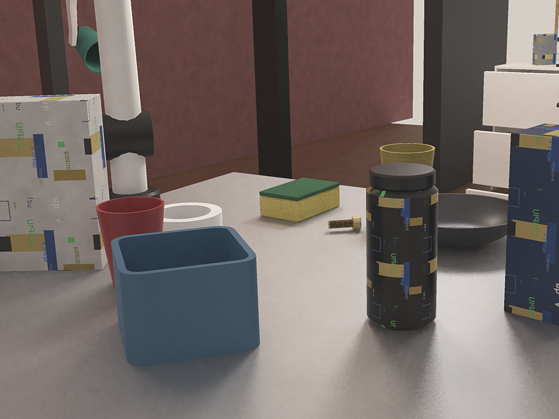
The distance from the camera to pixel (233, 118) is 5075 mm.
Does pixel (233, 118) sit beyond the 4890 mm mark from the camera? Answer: yes
